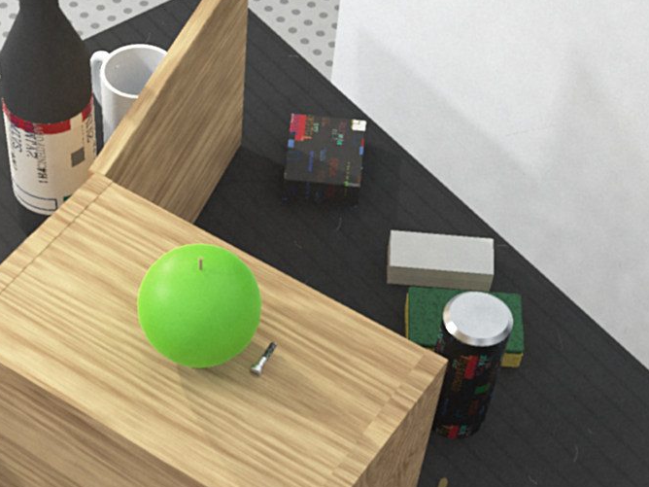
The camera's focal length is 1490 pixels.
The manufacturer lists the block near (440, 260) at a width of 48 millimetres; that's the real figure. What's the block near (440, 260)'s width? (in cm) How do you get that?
True span = 4.8 cm, as given
Answer: 4.8 cm
